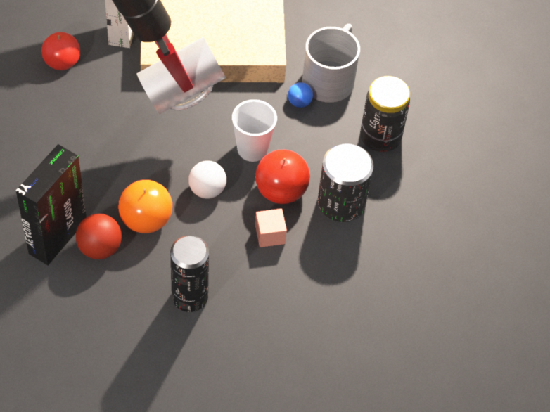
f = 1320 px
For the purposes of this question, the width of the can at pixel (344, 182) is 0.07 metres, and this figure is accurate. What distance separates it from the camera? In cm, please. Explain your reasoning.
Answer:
Actual size ≈ 7.0 cm, as given
Opposite edges: (320, 179), (369, 186)
Apparent size = √((369 - 320)² + (186 - 179)²) = 49 px
Depth = focal length × actual size / apparent size = 1320 × 7.0 / 49 = 188.6 cm
